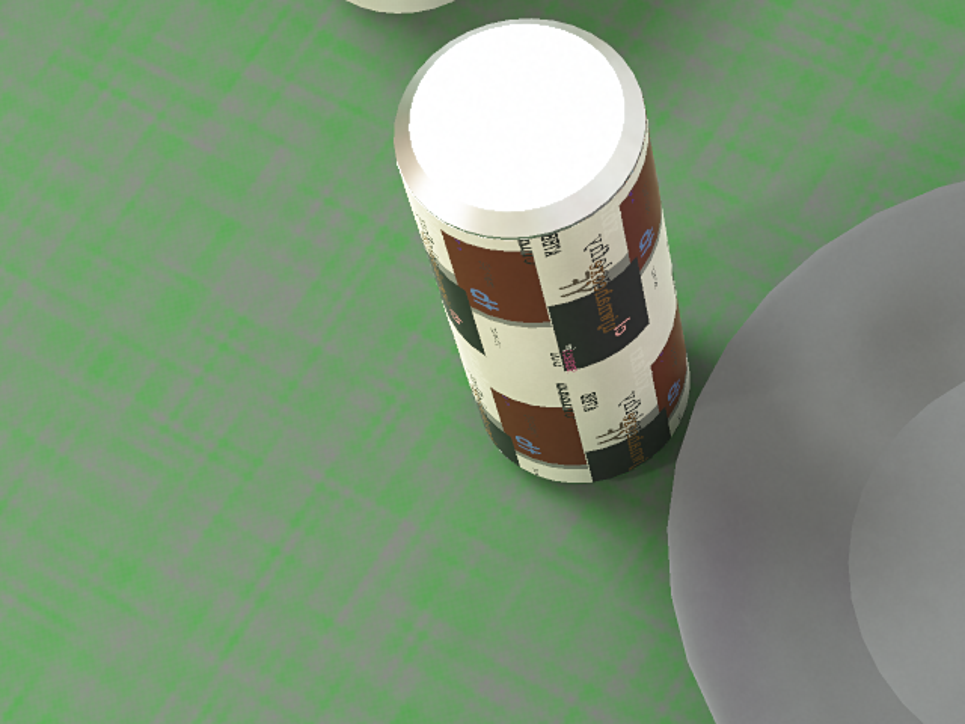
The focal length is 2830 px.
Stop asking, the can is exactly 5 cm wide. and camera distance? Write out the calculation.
Physical size ≈ 5.0 cm, as given
Edge pixels: (433, 271), (665, 232)
Apparent size = sqrt((665 - 433)^2 + (271 - 232)^2) = 235 px
Depth = focal length * physical size / apparent size = 2830 * 5.0 / 235 = 60.2 cm
